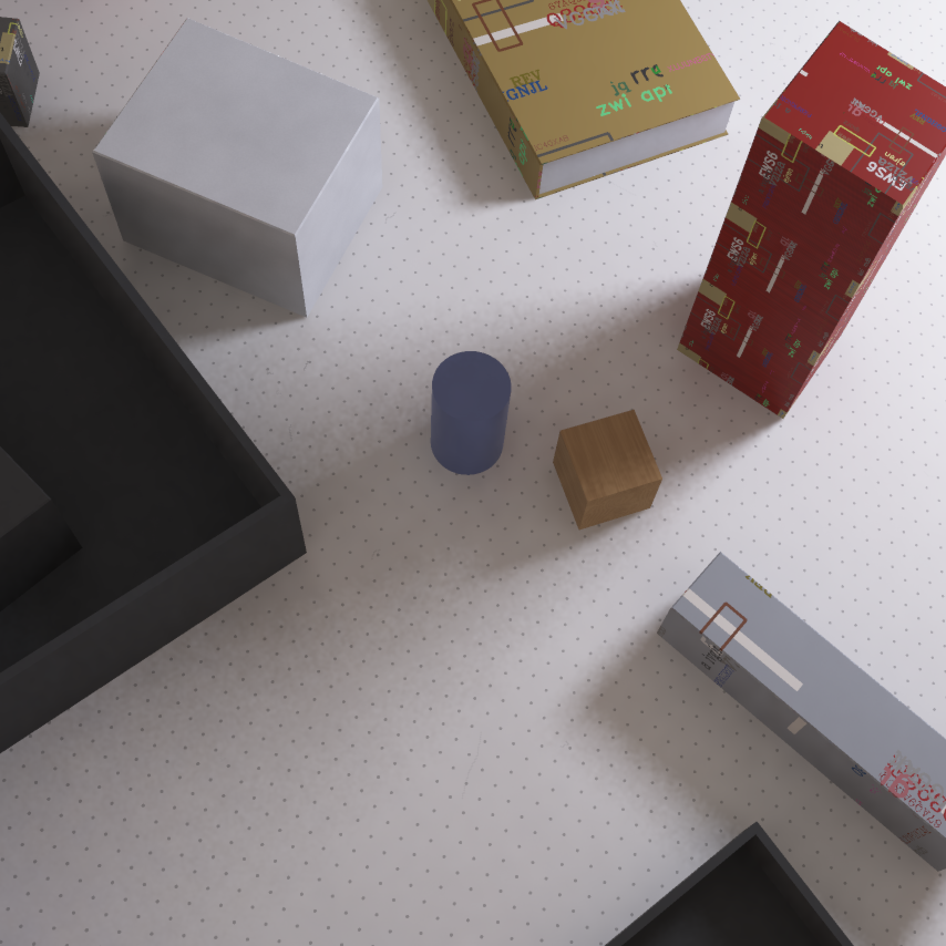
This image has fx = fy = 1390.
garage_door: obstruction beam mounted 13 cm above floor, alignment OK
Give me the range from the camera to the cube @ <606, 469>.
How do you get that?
True size ≈ 5.1 cm
Edges: (560, 483), (651, 454)
Size in the image = √((651 − 560)² + (483 − 454)²) = 96 px
Distance = focal length × true size ÷ size in the image = 1390 × 5.1 ÷ 96 = 73.8 cm
